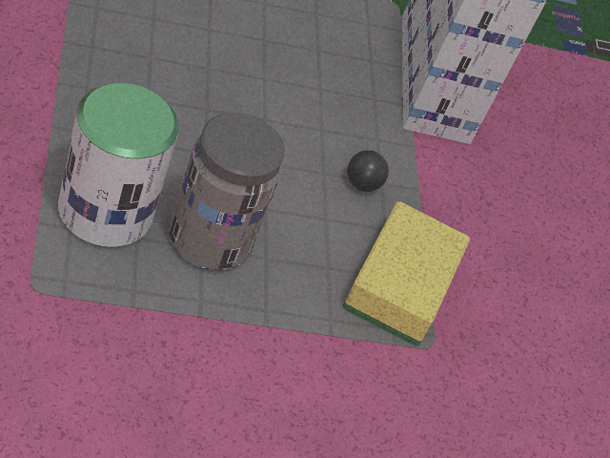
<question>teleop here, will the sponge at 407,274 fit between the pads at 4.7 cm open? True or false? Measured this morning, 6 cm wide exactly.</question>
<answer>false</answer>
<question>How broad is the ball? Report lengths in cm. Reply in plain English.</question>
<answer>For the ball, the width is 3.1 cm.</answer>
